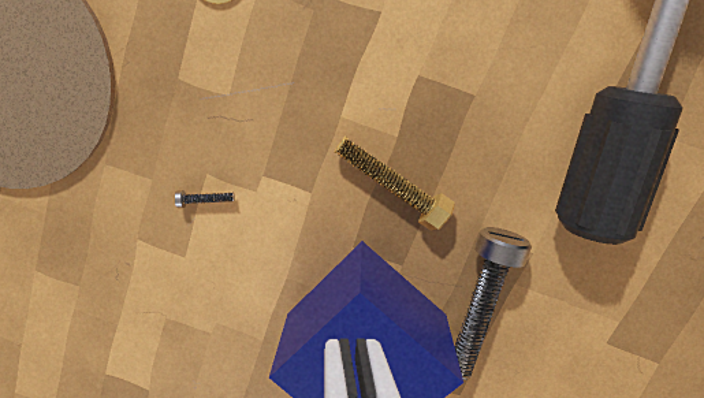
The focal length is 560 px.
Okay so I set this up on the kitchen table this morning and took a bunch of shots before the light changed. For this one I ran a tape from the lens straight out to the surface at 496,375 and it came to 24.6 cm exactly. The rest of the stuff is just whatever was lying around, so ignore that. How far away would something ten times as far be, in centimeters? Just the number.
246

